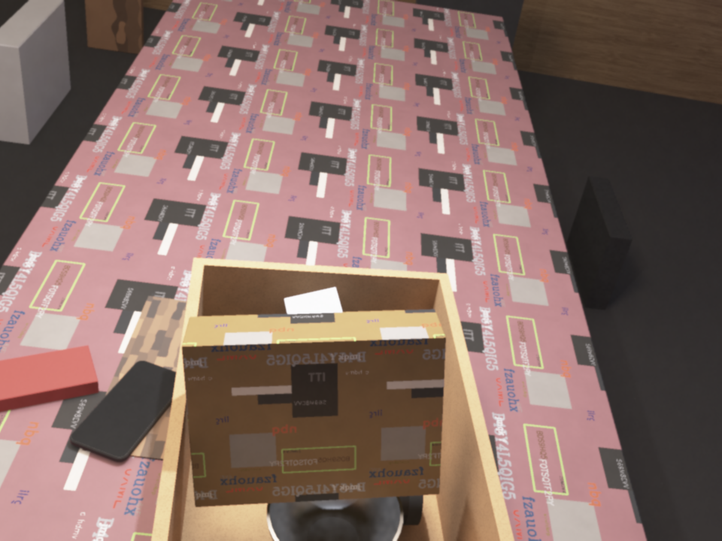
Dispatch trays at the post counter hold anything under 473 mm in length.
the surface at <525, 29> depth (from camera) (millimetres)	4370
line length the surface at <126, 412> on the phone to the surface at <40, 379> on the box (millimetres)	111
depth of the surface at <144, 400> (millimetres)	1019
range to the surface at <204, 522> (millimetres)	899
